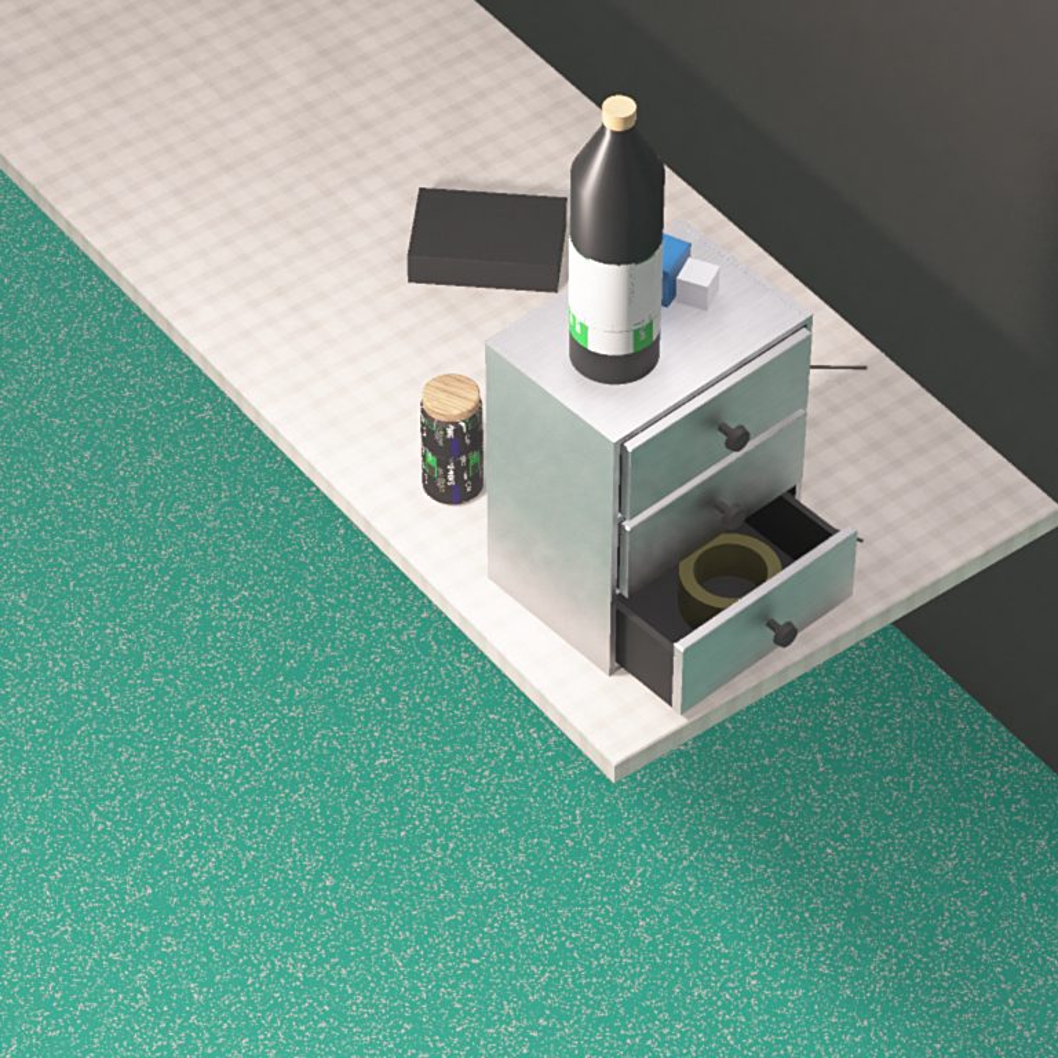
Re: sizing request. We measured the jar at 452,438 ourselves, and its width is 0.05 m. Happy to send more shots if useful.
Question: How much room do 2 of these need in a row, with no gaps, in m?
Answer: 0.1 m

